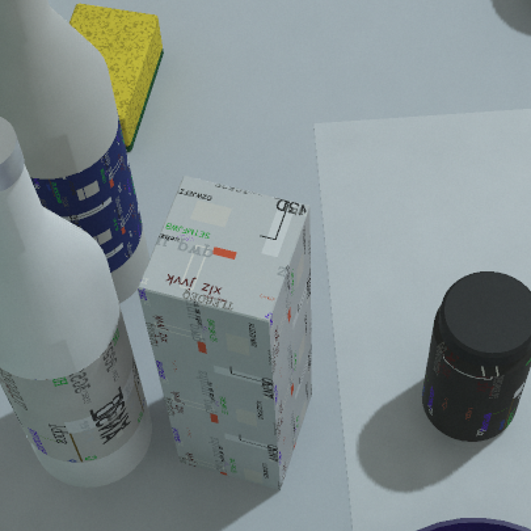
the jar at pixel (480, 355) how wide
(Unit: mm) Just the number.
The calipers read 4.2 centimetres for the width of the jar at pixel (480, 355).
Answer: 42
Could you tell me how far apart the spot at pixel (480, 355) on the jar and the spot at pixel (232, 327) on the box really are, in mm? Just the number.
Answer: 116
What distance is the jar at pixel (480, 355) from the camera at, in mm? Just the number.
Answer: 514
